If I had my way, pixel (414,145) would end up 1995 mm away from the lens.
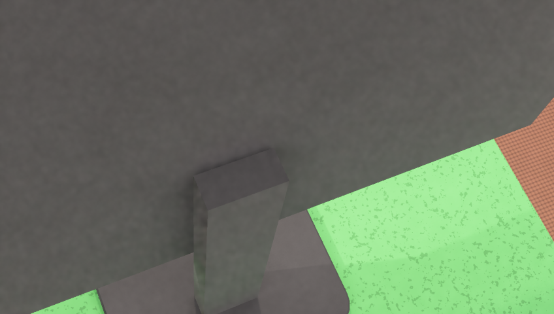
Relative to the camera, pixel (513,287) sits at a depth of 755 mm.
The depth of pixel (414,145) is 602 mm.
